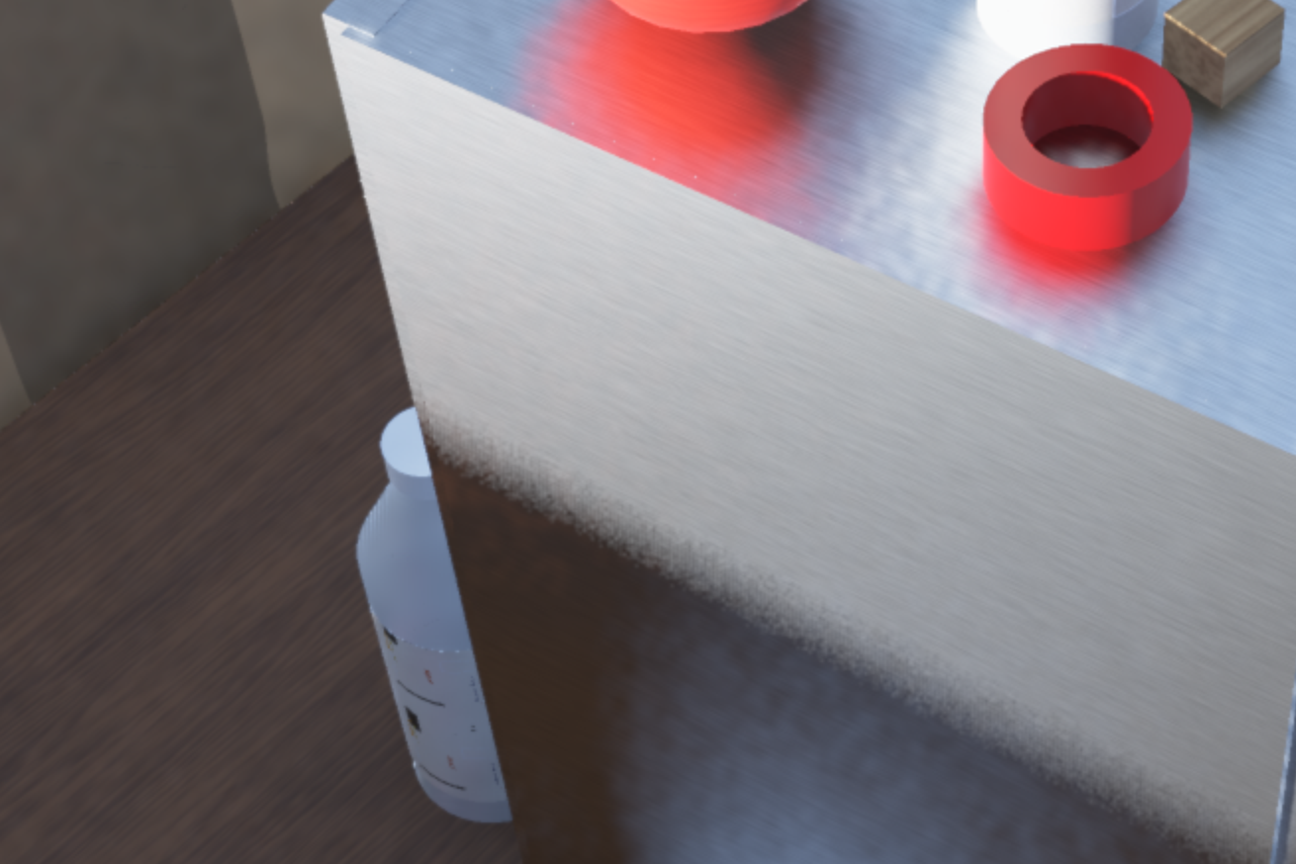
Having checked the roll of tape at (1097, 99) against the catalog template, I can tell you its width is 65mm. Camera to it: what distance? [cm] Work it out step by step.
Real span ≈ 6.5 cm (given)
Opposite edges: (982, 147), (1190, 147)
Apparent span = 1190 - 982 = 208 px
Focal length ≈ 3290 px
Distance = focal length · real span / apparent span = 3290 · 6.5 / 208 = 102.8 cm
